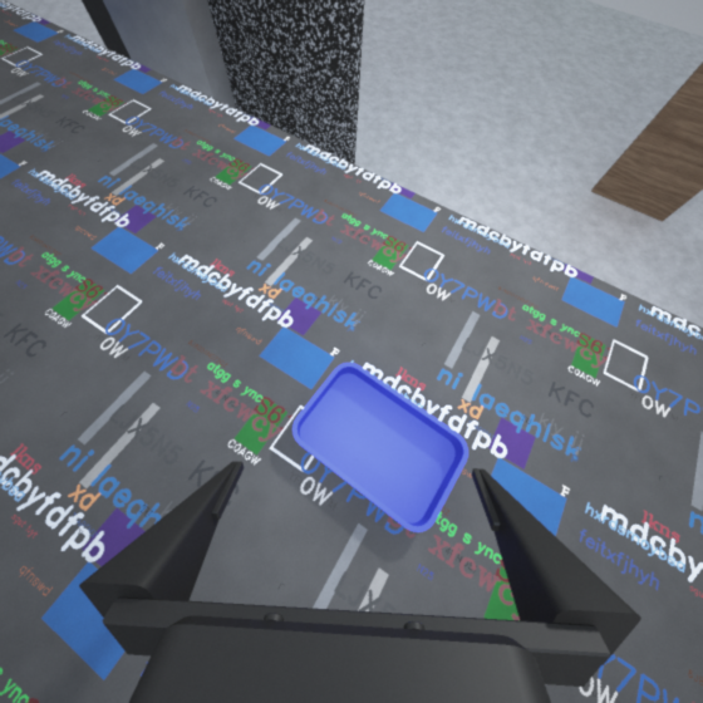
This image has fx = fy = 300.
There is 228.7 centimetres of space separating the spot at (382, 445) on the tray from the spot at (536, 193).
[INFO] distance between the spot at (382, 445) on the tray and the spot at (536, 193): 228.7 centimetres
